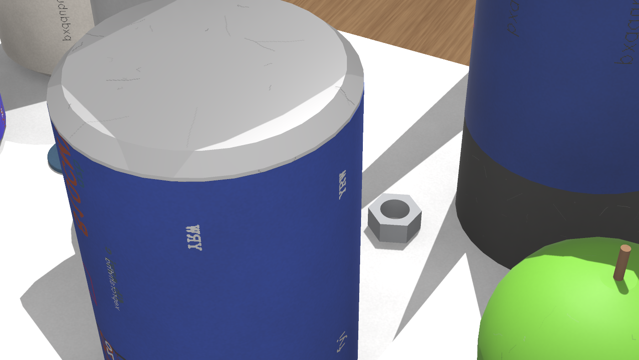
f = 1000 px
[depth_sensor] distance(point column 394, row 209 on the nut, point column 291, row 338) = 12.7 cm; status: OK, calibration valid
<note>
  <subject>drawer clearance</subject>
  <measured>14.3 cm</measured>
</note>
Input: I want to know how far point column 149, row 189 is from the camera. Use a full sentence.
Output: The camera is separated from point column 149, row 189 by 23.5 cm.
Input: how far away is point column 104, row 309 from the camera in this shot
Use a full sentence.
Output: Seen from the camera, point column 104, row 309 lies at a depth of 28.1 cm.
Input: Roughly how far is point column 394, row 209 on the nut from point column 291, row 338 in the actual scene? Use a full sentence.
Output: Taking depth into account, point column 394, row 209 on the nut and point column 291, row 338 are 12.7 cm apart.
